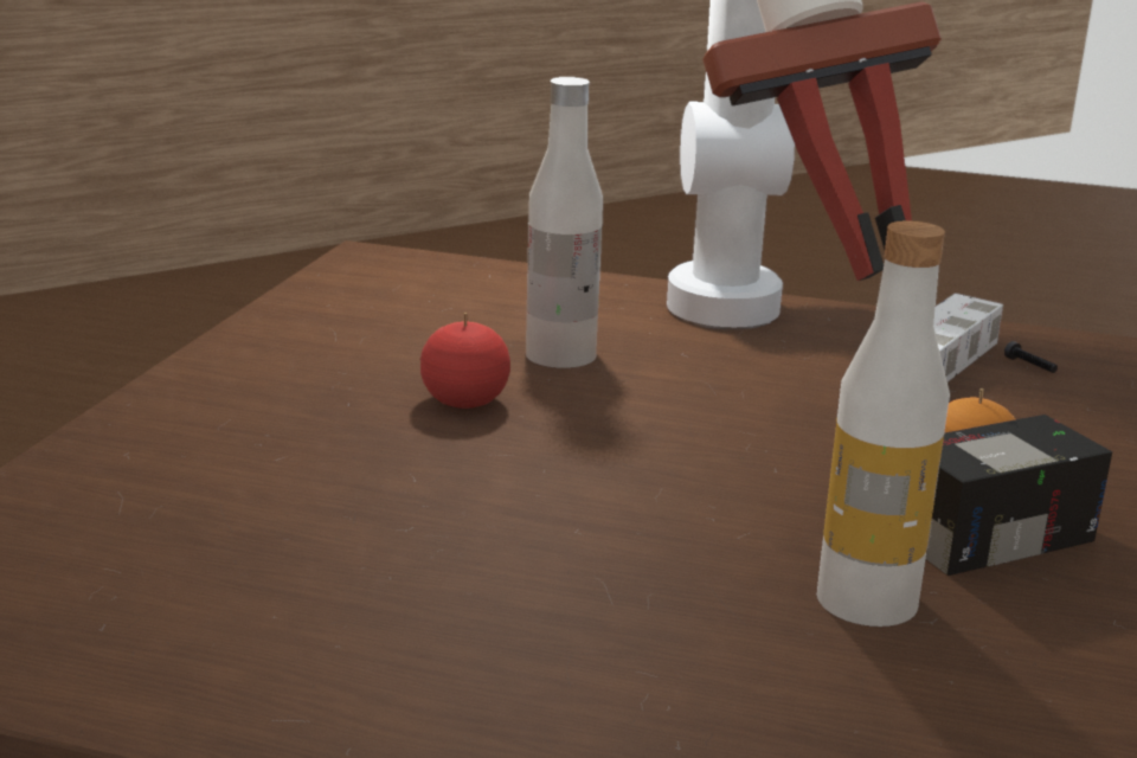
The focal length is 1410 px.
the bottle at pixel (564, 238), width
2.3 inches.

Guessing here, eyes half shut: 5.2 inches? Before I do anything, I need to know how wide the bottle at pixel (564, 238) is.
2.3 inches.

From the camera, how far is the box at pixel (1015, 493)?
34.4 inches.

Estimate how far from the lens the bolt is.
47.7 inches.

